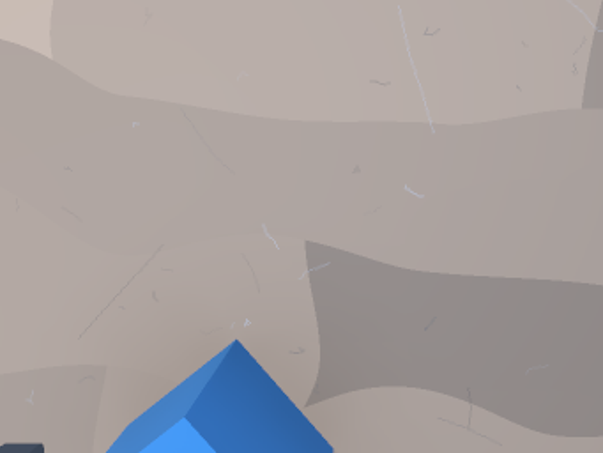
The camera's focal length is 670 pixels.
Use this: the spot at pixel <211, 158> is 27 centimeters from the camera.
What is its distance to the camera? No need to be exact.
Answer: 27 centimeters
